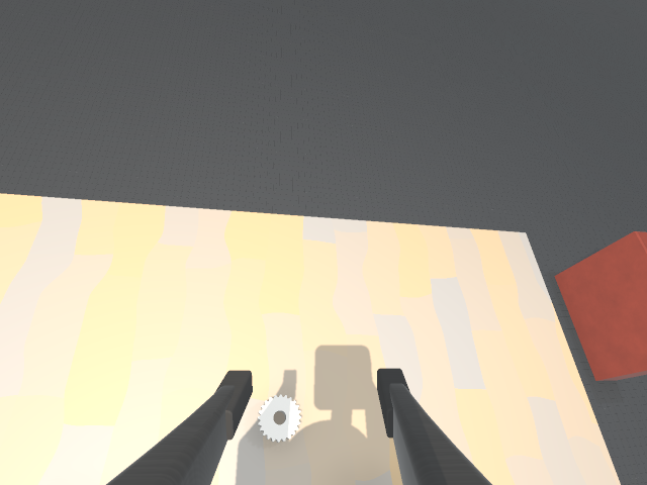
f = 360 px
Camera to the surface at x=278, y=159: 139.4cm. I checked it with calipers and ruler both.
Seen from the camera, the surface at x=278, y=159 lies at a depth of 139.4cm.
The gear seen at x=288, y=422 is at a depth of 31.4cm.
